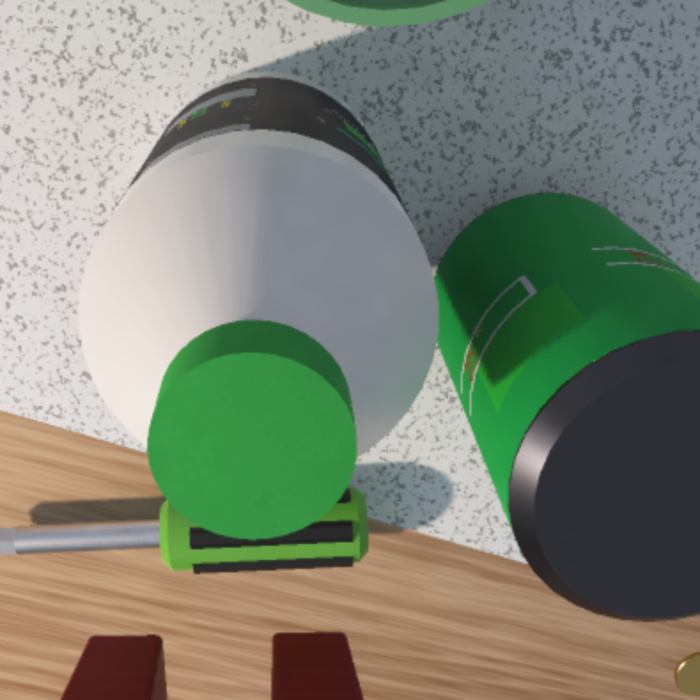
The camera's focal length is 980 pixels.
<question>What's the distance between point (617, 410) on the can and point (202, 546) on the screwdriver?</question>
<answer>about 160 millimetres</answer>
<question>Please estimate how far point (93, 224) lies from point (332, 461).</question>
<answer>about 175 millimetres</answer>
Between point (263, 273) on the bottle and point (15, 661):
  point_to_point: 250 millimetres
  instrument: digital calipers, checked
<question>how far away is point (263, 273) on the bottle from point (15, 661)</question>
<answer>250 millimetres</answer>
